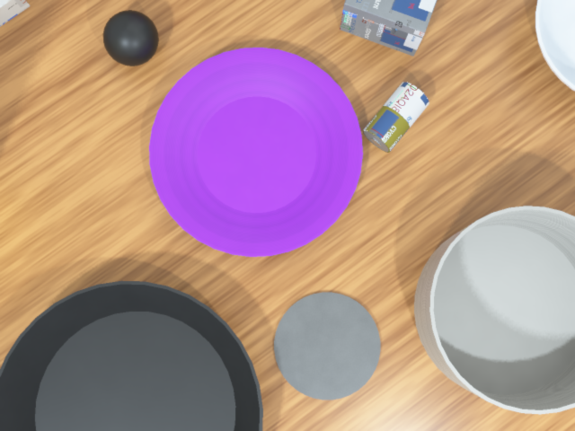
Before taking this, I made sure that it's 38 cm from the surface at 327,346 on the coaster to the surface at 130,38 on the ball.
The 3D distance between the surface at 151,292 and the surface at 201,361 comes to 9.3 cm.
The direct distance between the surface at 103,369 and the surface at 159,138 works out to 24.9 cm.
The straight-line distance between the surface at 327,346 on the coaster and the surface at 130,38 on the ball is 38 cm.
